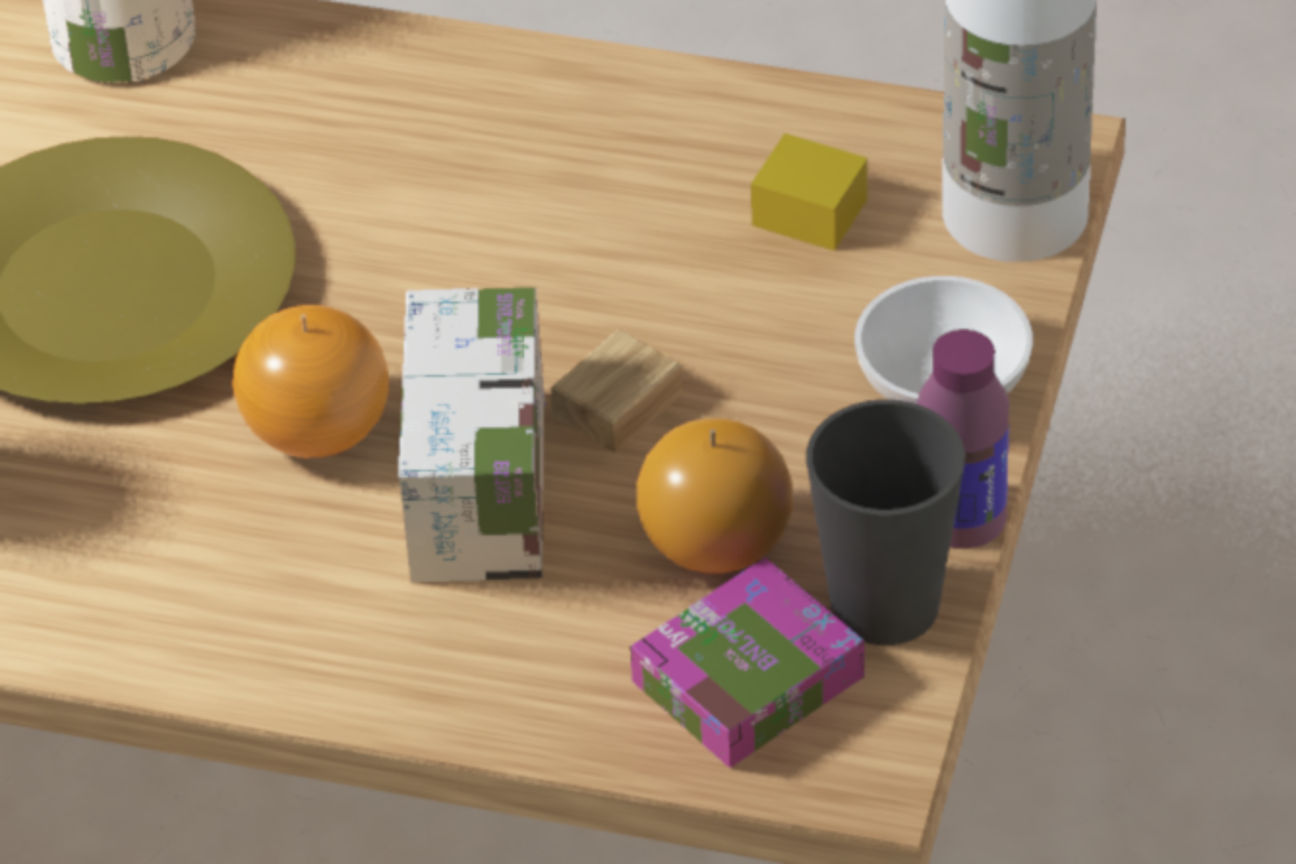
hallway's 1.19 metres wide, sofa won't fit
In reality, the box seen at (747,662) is 0.09 metres wide.
